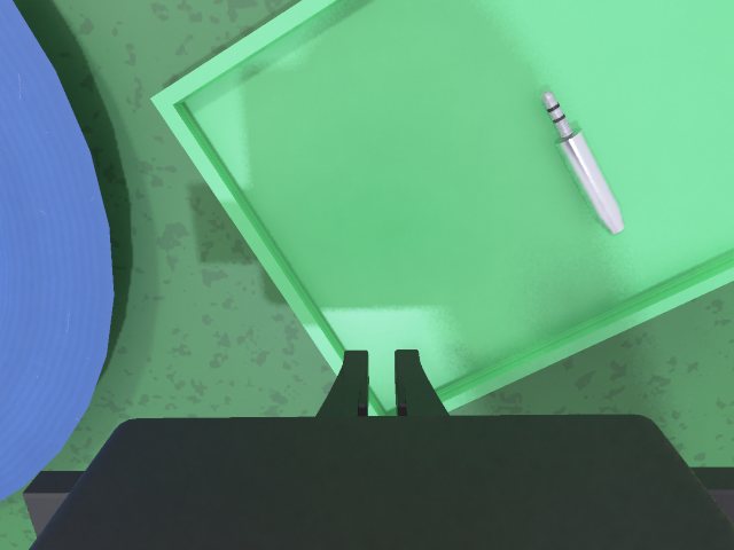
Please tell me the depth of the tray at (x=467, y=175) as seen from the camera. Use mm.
Approximately 161 millimetres
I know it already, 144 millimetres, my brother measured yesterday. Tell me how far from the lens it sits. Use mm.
144 millimetres
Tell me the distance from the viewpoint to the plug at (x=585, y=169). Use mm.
Approximately 136 millimetres
